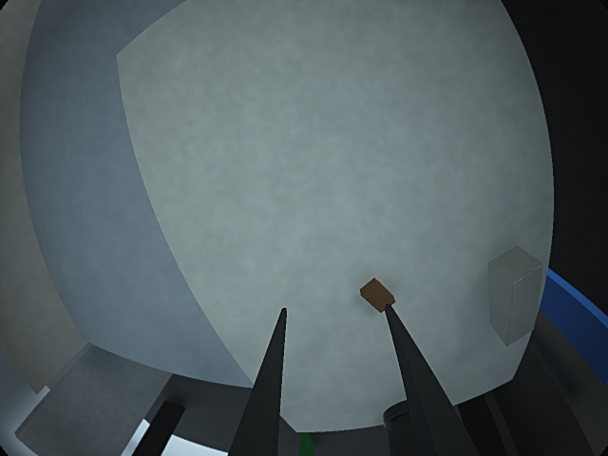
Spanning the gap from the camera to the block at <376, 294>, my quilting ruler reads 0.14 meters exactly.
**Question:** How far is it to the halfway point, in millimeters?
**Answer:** Going by the figure you gave, it's 70 mm.

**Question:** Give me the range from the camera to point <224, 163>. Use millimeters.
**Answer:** The scene depth at point <224, 163> is 133 mm.

